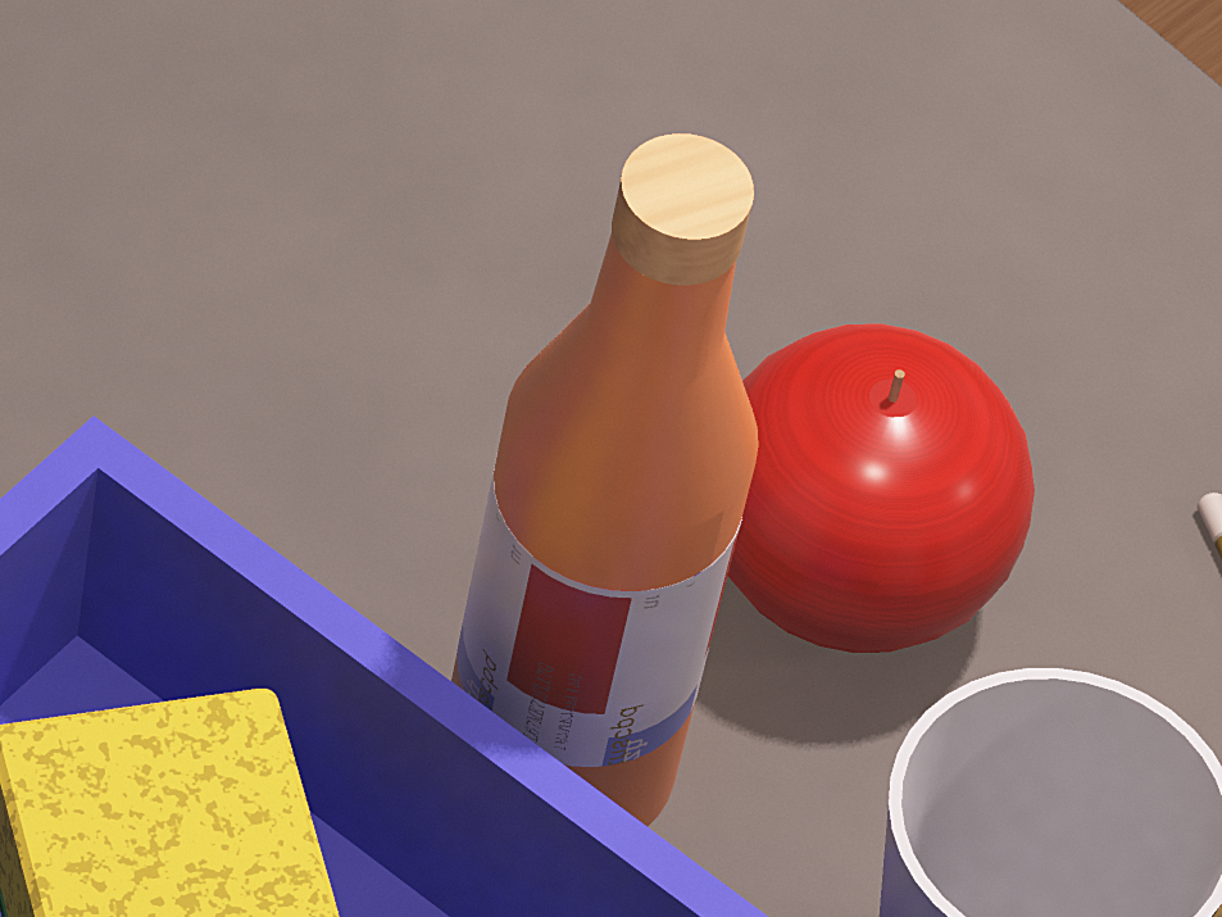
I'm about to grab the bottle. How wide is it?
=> 0.2 ft
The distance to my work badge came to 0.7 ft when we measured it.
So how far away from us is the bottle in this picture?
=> 5.4 ft
